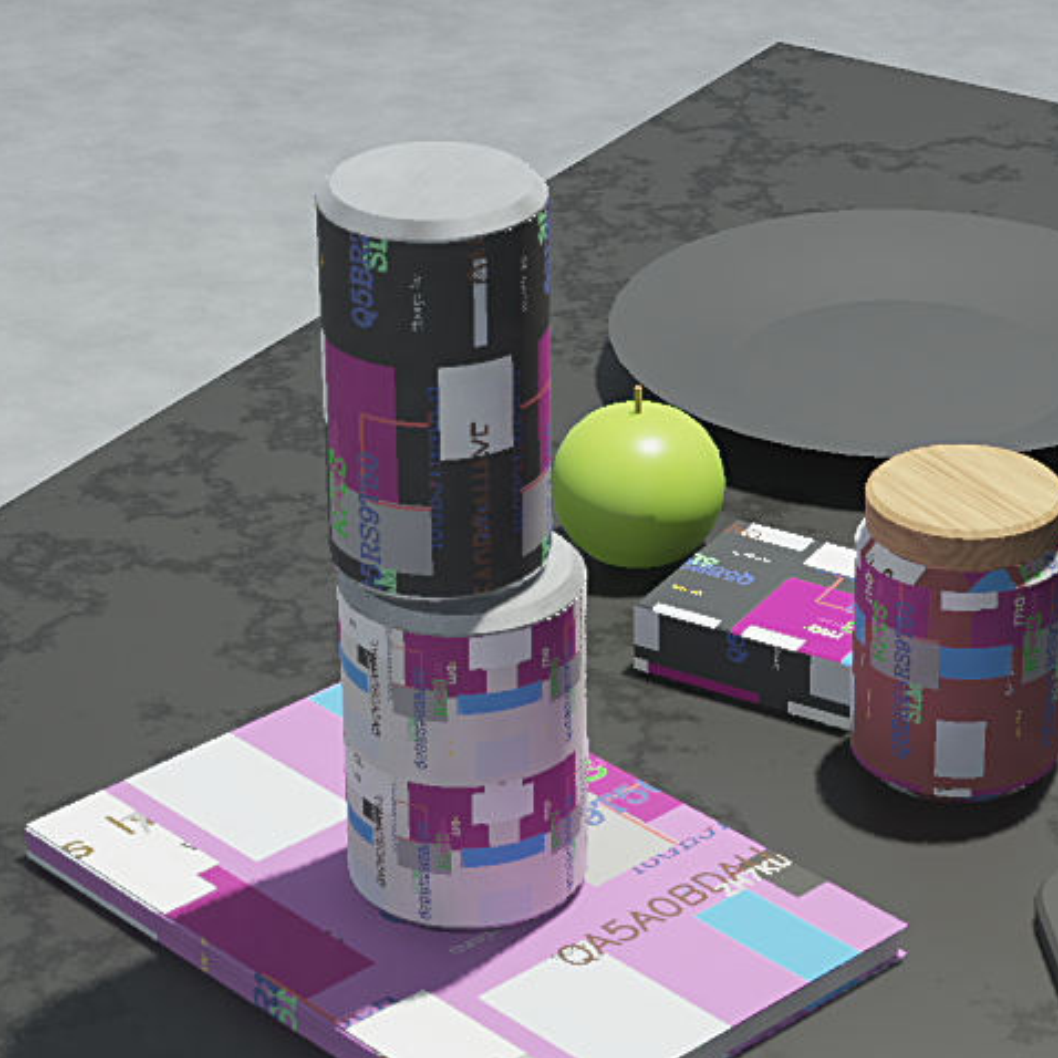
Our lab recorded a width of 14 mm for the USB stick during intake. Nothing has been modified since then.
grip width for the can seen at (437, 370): 64 mm.
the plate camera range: 1580 mm.
